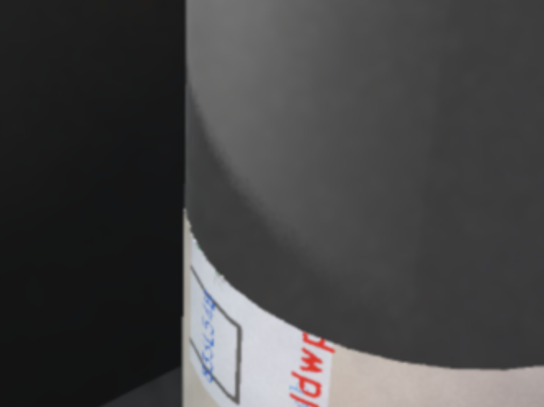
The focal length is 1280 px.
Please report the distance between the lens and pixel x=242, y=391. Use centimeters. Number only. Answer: 21.3
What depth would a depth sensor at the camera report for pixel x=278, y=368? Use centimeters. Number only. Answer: 20.3
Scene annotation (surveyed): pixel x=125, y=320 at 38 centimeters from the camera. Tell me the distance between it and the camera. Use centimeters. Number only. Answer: 38
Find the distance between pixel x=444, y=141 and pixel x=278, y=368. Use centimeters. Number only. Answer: 5.3
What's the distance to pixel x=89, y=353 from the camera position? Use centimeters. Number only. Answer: 37.9
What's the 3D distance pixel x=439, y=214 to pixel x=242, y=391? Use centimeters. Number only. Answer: 5.5
